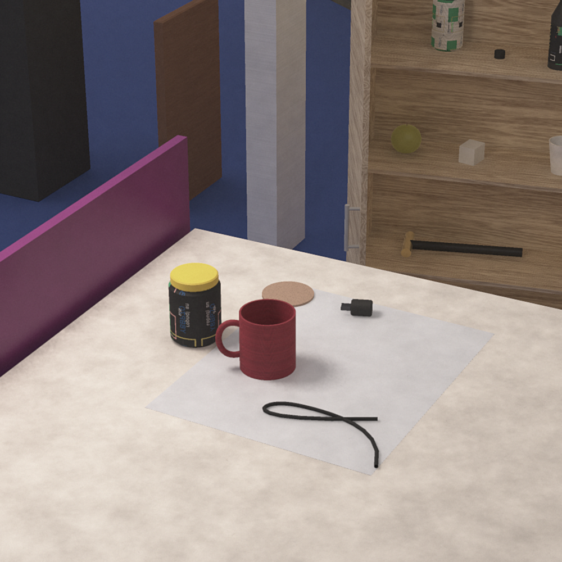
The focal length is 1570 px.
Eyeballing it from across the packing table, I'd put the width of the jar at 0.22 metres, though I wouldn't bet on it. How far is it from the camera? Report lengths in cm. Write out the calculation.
Physical size ~ 8.1 cm
Edge pixels: (169, 305), (221, 304)
Size in the image = sqrt((221 - 169)**2 + (305 - 304)**2) = 52 px
Depth = focal length * physical size / size in the image = 1570 * 8.1 / 52 = 244.6 cm
